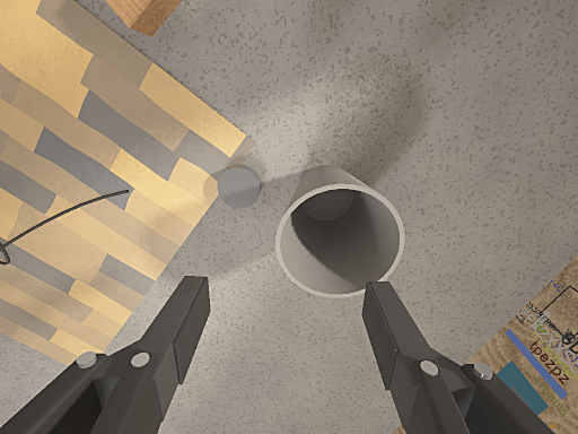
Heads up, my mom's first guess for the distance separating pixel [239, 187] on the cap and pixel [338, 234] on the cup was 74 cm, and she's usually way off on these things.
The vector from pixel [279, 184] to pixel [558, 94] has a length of 24 cm.
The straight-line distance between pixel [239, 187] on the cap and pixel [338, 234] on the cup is 10 cm.
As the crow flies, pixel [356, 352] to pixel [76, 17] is 42 cm.
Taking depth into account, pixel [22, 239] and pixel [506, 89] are 48 cm apart.
